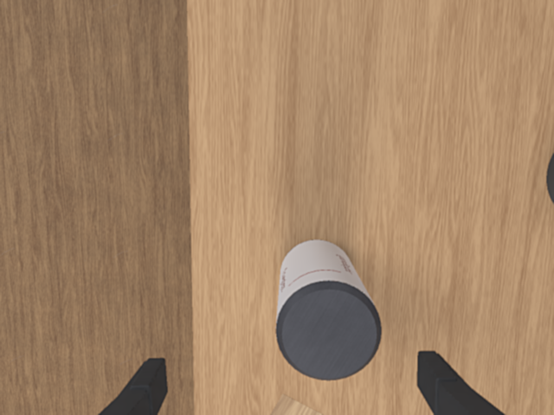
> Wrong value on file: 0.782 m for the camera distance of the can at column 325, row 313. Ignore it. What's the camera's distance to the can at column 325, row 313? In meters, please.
0.236
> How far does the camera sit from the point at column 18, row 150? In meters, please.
1.007
